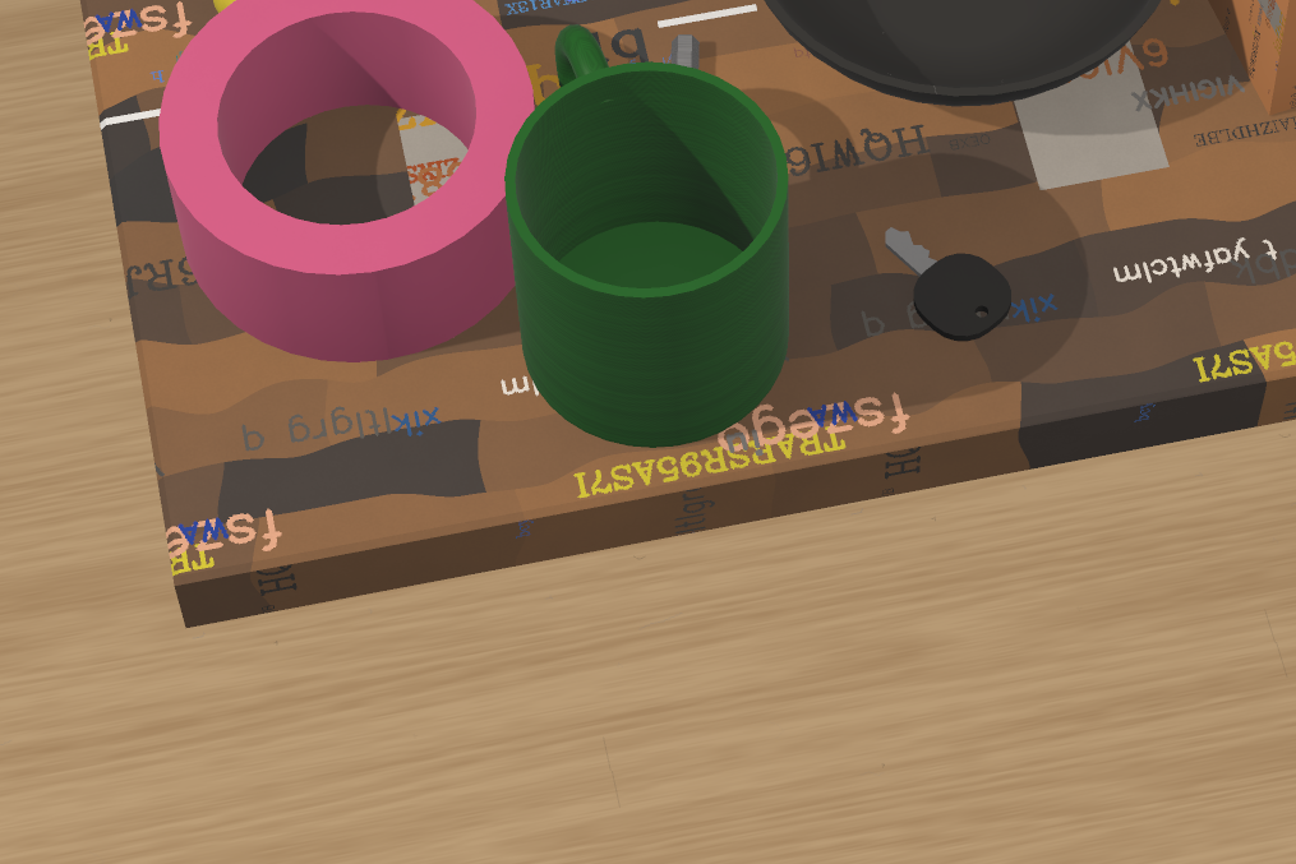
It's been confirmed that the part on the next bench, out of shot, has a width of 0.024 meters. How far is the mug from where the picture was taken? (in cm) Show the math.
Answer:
Actual span ≈ 11.3 cm
Edges: (646, 63), (646, 447)
Span in the image = 447 - 63 = 384 px
Focal length ≈ 4140 px
Depth = focal length * actual span / span in the image = 4140 * 11.3 / 384 = 121.8 cm
